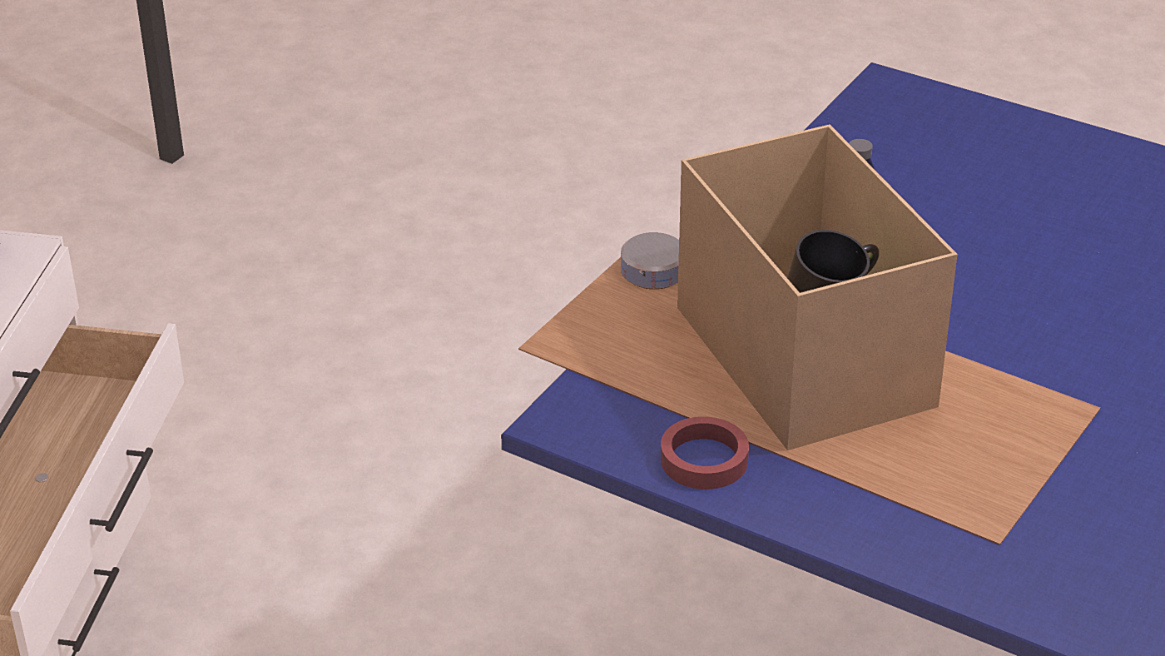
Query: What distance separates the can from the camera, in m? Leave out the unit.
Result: 2.7
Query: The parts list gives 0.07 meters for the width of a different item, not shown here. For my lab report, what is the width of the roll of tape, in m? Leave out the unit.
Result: 0.1
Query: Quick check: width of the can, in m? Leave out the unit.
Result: 0.07
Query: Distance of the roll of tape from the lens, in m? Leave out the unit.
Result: 2.39
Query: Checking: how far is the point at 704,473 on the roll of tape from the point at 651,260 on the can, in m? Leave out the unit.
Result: 0.4
